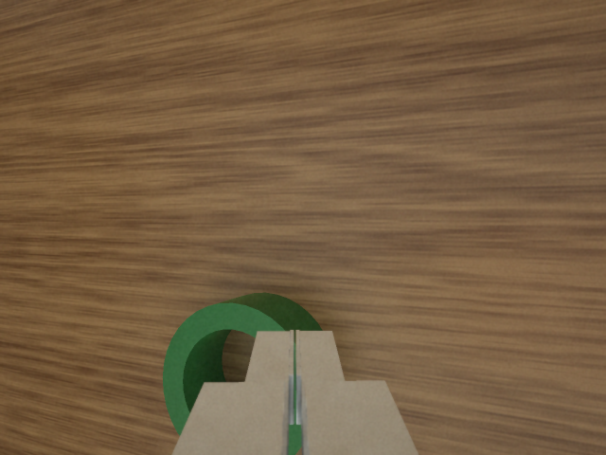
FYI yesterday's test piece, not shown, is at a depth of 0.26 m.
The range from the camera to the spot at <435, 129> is 0.251 m.
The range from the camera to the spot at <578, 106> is 0.224 m.
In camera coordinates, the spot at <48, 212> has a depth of 0.376 m.
